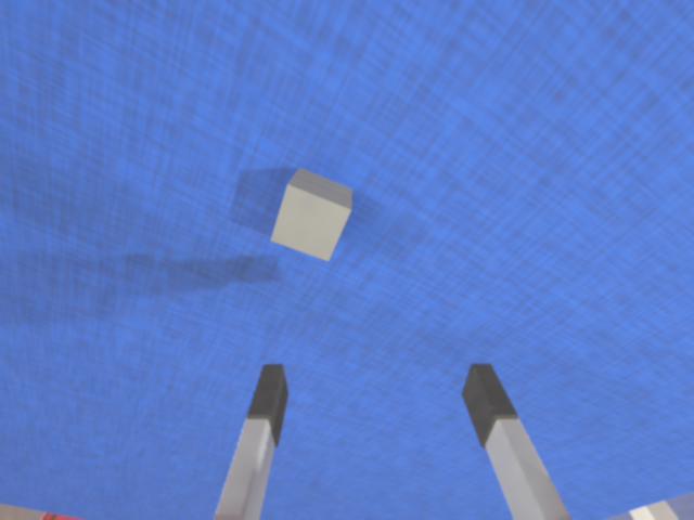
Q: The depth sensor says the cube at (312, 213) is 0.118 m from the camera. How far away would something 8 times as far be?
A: That comes to 0.944 m.
